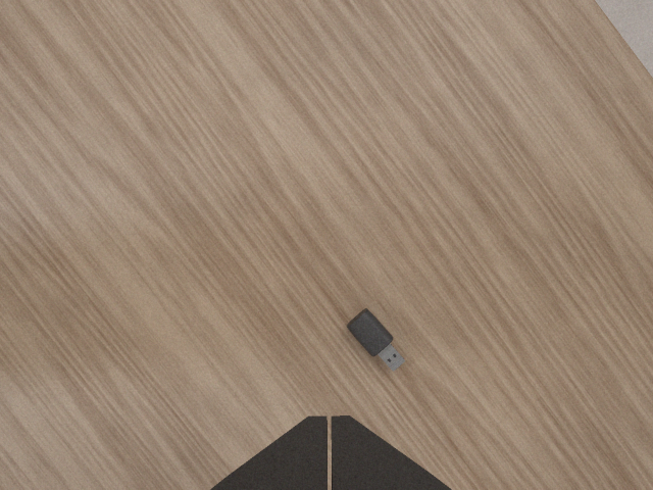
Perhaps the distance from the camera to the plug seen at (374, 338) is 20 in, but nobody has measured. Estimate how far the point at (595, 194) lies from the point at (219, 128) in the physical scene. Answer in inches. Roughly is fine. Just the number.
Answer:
8
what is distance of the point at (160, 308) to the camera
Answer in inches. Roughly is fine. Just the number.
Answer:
10
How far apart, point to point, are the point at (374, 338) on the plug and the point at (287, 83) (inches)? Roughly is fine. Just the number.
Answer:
5
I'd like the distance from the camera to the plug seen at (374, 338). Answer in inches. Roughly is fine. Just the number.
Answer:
10
